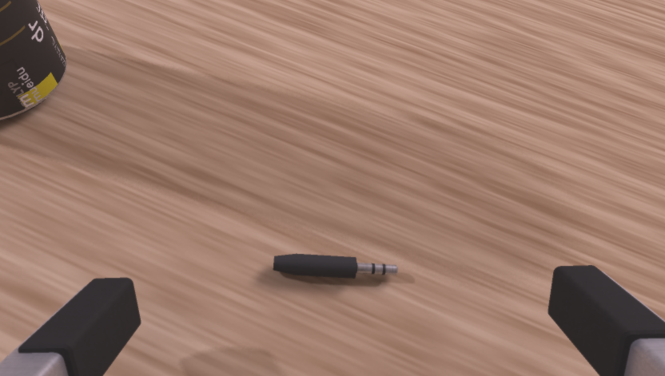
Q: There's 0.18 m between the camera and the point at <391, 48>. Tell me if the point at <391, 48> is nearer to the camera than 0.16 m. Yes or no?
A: No
